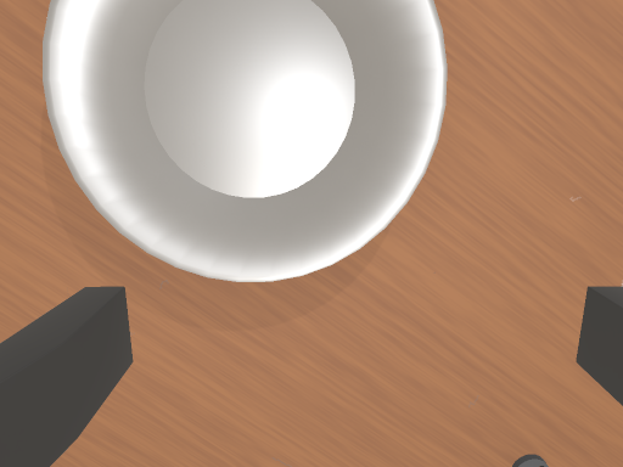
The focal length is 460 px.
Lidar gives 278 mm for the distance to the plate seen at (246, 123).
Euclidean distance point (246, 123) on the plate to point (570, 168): 201 mm
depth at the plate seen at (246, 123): 278 mm
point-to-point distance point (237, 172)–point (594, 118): 218 mm
